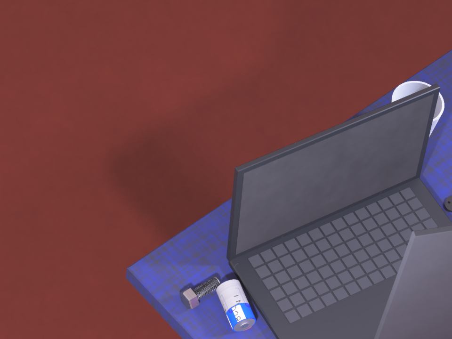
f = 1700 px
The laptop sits 7.6 feet from the camera.
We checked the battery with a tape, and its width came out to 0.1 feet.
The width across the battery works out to 0.1 feet.
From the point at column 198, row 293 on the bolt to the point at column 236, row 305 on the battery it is 0.2 feet.
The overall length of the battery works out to 0.2 feet.
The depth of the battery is 6.9 feet.
